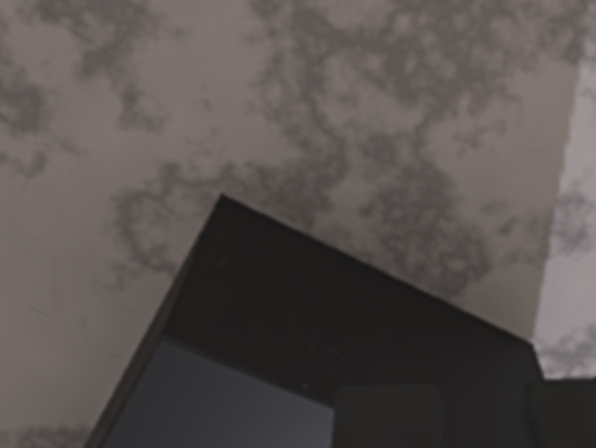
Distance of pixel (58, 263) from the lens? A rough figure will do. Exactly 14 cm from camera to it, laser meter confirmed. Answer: 14 cm
